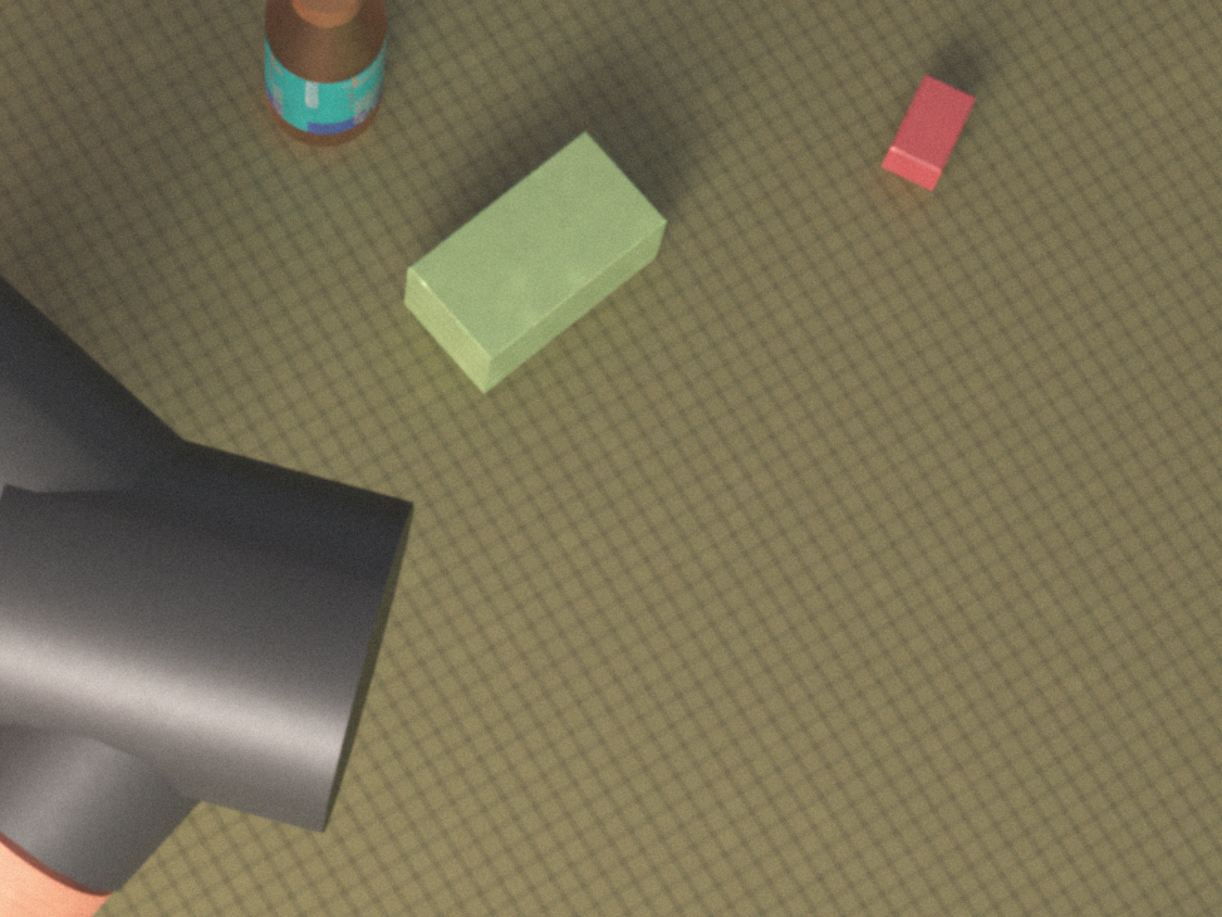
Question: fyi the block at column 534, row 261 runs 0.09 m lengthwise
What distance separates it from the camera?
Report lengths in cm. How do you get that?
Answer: Actual size ≈ 9.0 cm (given)
Endpoints: (435, 338), (632, 182)
Size in the image = √((632 − 435)² + (338 − 182)²) = 251 px
Focal length ≈ 3300 px
Depth = focal length × actual size ÷ size in the image = 3300 × 9.0 ÷ 251 = 118.3 cm
